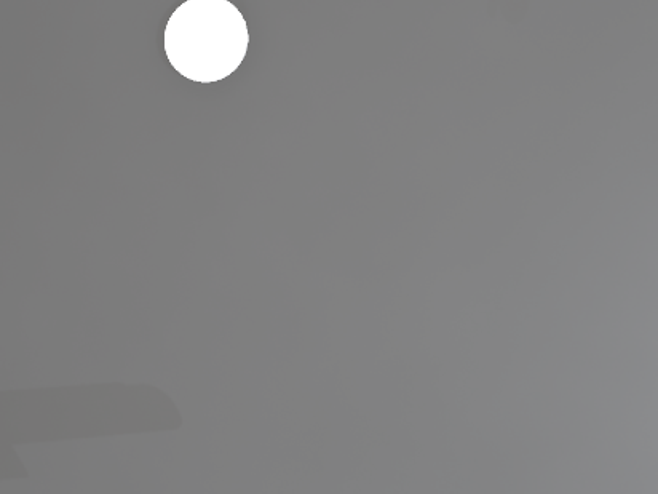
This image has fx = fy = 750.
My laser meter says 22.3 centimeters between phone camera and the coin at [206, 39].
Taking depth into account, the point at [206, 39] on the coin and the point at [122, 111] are 3.4 centimeters apart.
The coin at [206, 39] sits 22.3 centimeters from the camera.
